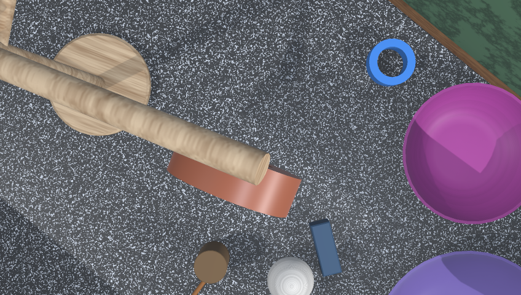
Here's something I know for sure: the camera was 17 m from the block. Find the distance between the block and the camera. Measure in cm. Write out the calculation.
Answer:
17 m can't be right, so I'll go by the picture.
True size ~ 5.8 cm
Opposite edges: (318, 220), (332, 274)
Apparent size = sqrt((332 - 318)**2 + (274 - 220)**2) = 56 px
Focal length ~ 580 px
Distance = focal length * true size / apparent size = 580 * 5.8 / 56 = 60.1 cm
